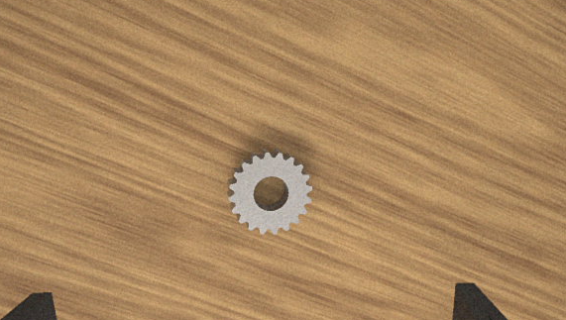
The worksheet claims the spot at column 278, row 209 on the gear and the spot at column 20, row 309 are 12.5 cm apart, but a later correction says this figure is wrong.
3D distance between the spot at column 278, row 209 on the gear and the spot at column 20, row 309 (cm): 8.7
